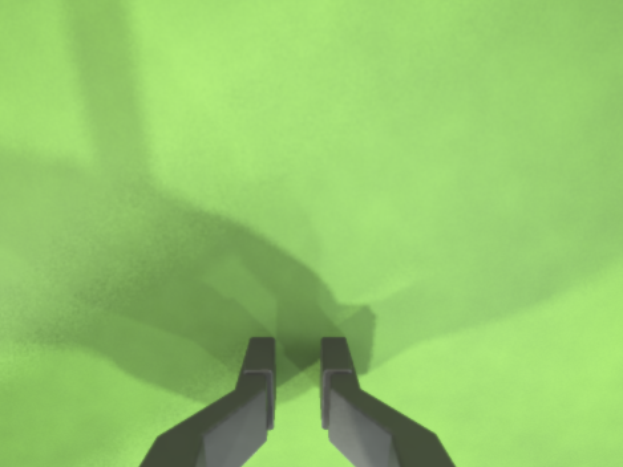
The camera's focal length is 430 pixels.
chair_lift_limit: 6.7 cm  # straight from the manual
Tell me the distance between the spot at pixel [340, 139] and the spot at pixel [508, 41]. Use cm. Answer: Estimated: 5.1 cm.
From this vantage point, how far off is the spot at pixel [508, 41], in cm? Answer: That's 11.5 cm.
